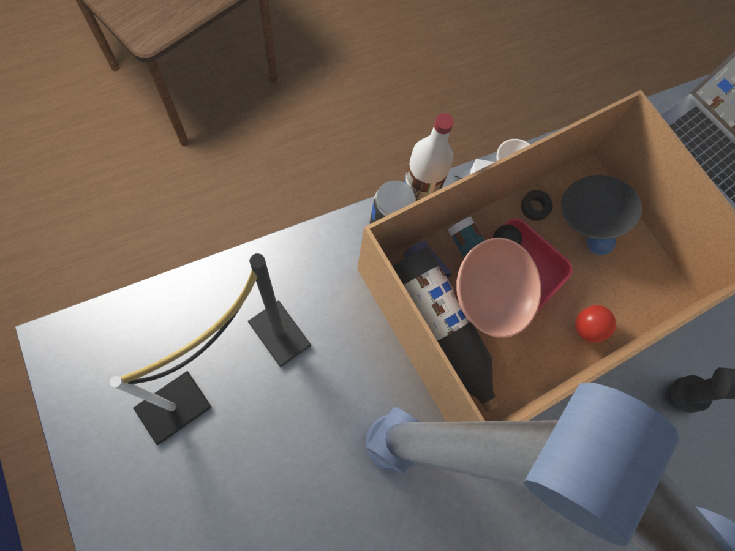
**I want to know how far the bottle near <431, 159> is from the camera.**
approximately 107.8cm

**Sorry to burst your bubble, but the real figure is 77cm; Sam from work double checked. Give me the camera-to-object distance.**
77cm

